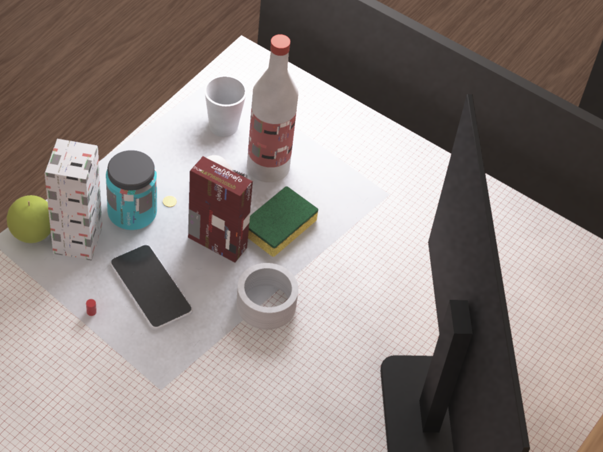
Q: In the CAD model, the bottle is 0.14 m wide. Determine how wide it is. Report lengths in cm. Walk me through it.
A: True size: about 14.0 cm (given)
Answer: 14.0 cm
